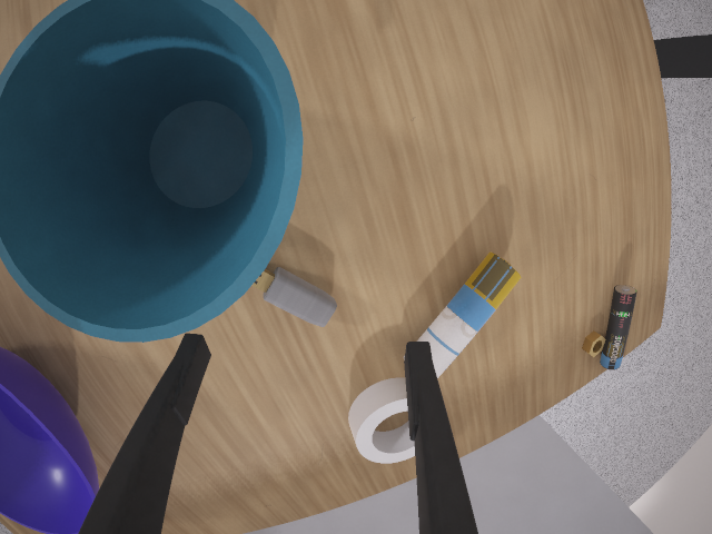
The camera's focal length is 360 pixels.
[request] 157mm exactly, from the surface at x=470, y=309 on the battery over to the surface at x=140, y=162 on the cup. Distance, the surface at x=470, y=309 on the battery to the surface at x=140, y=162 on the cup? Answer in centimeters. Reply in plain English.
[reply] 15.7 cm
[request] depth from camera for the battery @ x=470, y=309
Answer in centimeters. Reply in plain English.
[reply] It's 16.5 cm away.
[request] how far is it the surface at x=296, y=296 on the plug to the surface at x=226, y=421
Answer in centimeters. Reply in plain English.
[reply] 8.9 cm
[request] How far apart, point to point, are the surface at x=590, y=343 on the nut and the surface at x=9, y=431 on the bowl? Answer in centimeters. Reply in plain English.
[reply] Straight line: 40.4 cm.
